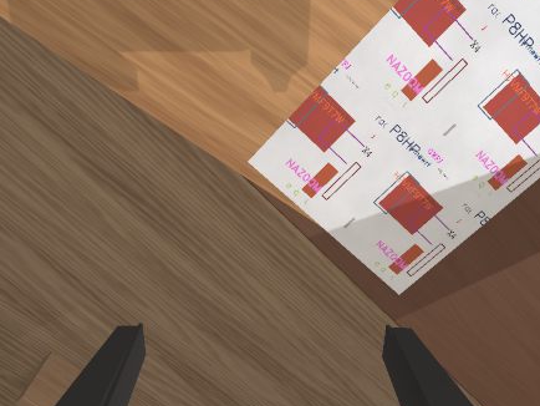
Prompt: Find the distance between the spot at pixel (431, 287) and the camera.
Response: Around 17.7 inches.

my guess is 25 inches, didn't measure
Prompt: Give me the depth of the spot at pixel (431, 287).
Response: 17.7 inches or so.

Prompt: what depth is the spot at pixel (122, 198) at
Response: The depth is 52.6 inches.

